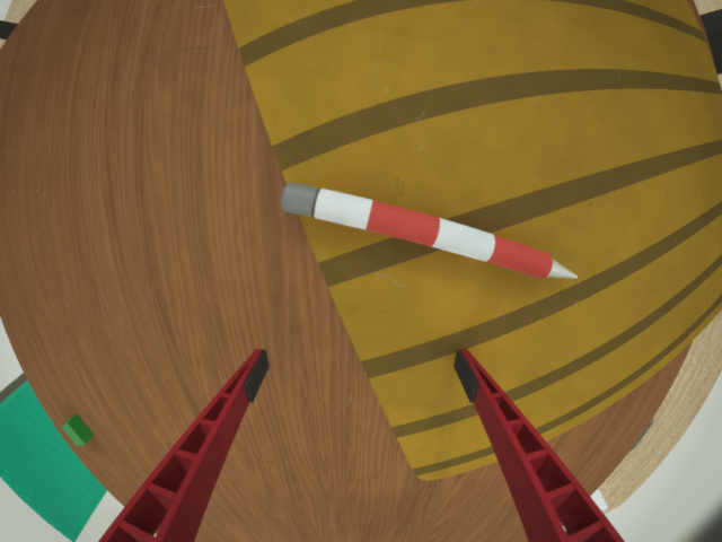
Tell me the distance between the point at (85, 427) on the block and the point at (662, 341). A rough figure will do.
roughly 51cm
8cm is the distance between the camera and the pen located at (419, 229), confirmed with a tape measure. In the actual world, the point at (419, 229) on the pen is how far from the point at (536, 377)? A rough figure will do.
roughly 9cm
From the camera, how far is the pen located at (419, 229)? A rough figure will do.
8cm
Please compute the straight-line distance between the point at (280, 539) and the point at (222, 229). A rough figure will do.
roughly 31cm
